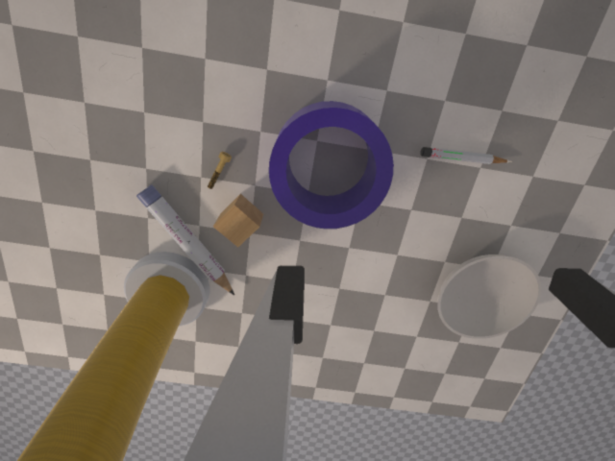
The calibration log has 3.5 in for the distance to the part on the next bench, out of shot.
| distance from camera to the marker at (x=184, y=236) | 14.4 in |
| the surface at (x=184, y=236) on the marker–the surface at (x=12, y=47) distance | 8.5 in |
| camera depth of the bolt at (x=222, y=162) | 13.4 in |
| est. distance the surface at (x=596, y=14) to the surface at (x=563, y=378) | 66.8 in |
